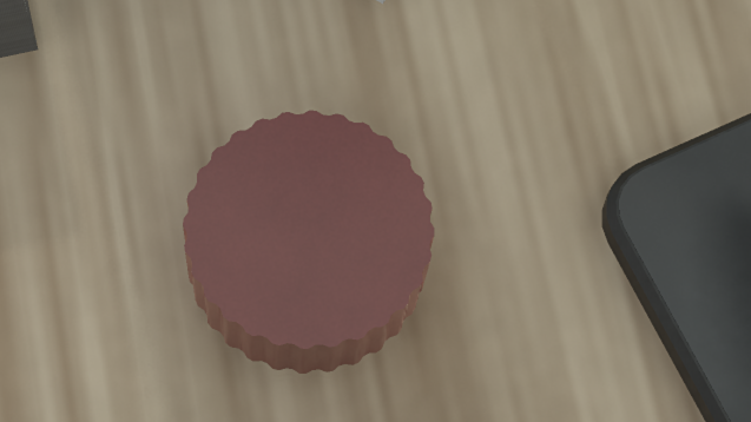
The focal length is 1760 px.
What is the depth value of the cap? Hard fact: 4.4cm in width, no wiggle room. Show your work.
Physical size ≈ 4.4 cm (your figure)
Edges: (185, 248), (434, 235)
Size in pixels = √((434 - 185)² + (248 - 235)²) = 249 px
Depth = focal length × physical size / size in pixels = 1760 × 4.4 / 249 = 31.1 cm
